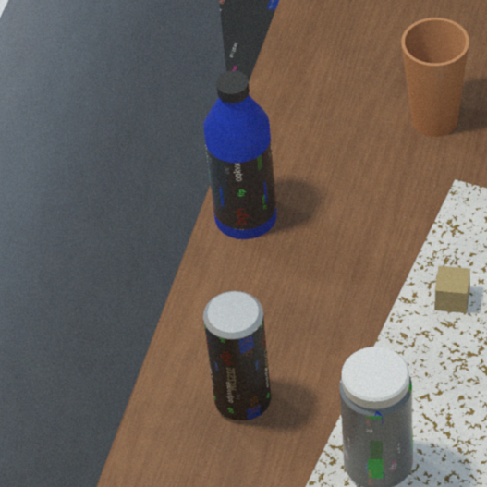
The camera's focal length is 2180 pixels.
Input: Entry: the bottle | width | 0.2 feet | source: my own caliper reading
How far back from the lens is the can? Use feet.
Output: The depth is 6.4 feet.
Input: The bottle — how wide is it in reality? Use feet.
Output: 0.2 feet, going by the figure you gave.
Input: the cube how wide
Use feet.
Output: 0.1 feet
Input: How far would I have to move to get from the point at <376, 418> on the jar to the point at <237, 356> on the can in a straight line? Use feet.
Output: It comes to 0.5 feet.
